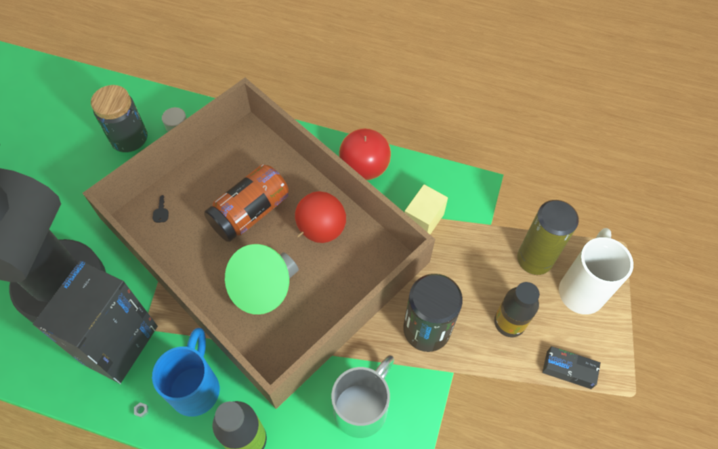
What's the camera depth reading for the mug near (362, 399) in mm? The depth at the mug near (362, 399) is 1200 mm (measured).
1200 mm
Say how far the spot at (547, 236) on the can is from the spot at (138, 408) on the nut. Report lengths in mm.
~784 mm
